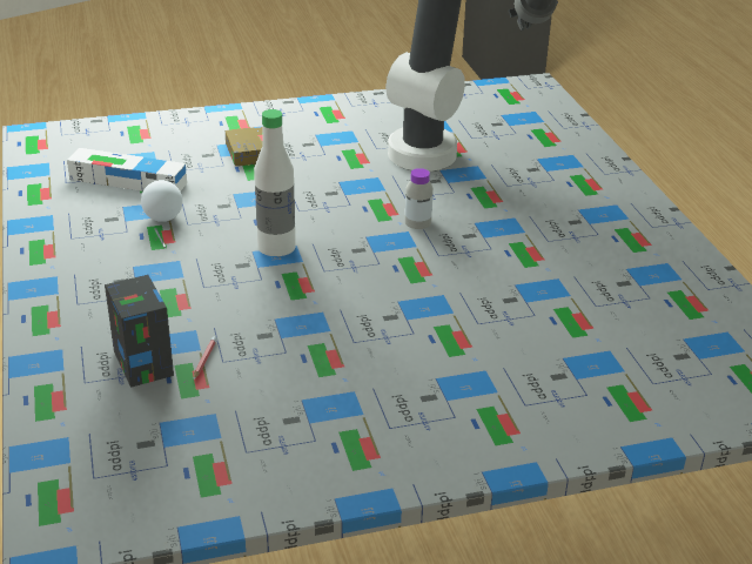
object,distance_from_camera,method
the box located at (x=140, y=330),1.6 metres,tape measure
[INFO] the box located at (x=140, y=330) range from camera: 1.6 metres
